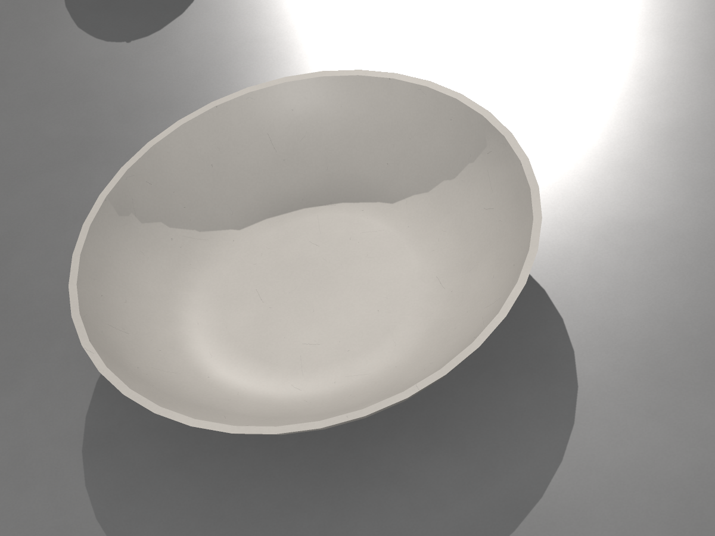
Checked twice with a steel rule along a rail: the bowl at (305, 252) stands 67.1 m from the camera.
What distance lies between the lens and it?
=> That 67.1 m doesn't fit this picture. I'd estimate 67.1 centimetres.
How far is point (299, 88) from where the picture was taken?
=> 69.3 centimetres.
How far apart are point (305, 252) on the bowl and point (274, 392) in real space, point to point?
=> 6.5 centimetres.
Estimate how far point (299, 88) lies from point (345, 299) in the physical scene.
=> 9.1 centimetres.
